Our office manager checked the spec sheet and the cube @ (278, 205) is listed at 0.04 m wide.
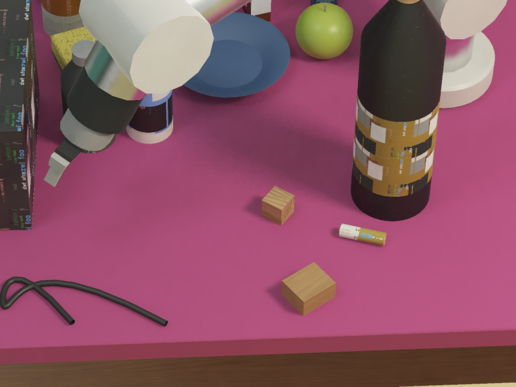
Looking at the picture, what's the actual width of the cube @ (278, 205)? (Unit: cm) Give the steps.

Real size = 4.0 cm (your figure)
No estimate is needed, so the answer is 4.0 cm.
